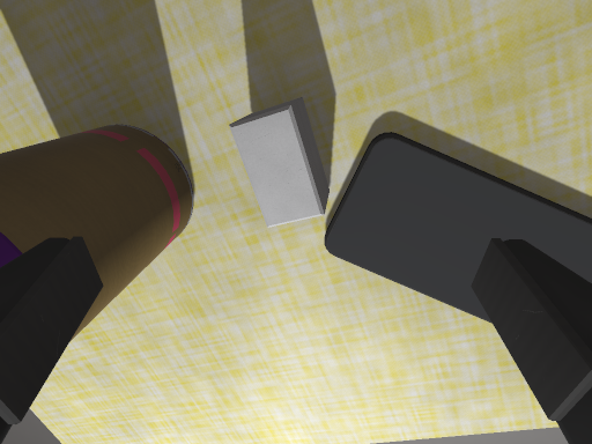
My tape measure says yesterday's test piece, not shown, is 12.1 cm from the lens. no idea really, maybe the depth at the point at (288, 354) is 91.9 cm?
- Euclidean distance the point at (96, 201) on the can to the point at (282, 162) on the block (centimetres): 7.4
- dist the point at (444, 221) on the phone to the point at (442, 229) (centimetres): 0.5
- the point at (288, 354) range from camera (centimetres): 24.4
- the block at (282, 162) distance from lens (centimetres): 14.8
